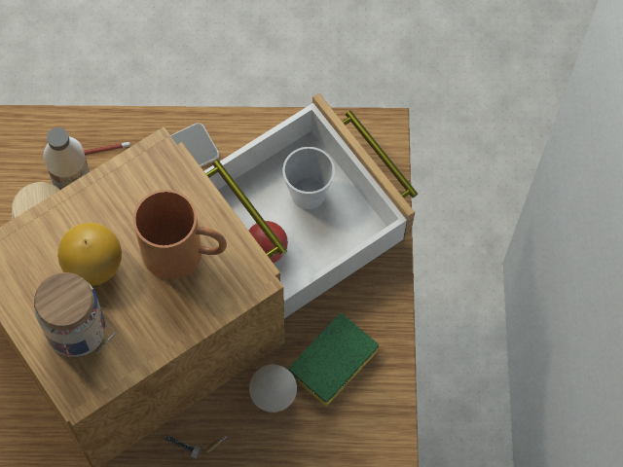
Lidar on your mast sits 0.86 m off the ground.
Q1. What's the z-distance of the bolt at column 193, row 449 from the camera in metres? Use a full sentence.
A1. The camera is separated from the bolt at column 193, row 449 by 2.02 m.

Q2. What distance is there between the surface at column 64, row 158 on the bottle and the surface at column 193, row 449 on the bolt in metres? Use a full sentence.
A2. Between the surface at column 64, row 158 on the bottle and the surface at column 193, row 449 on the bolt, the distance is 0.45 m.

